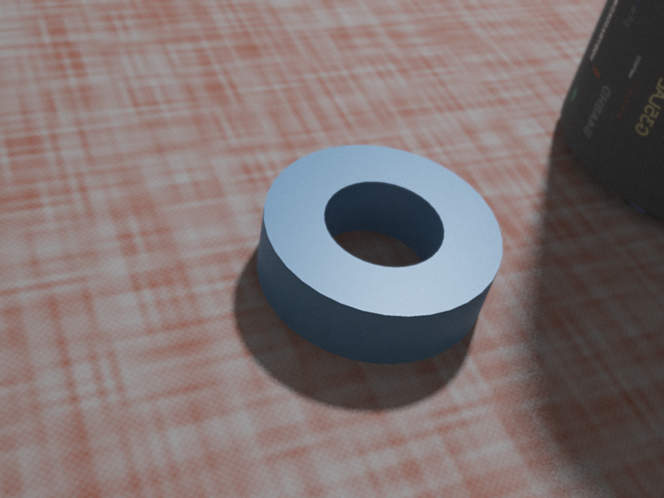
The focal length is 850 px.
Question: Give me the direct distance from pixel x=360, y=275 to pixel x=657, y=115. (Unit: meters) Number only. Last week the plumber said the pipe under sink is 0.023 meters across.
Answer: 0.105

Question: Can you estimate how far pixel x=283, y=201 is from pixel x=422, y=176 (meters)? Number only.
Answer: 0.042

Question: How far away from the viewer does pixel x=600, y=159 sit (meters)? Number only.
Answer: 0.268

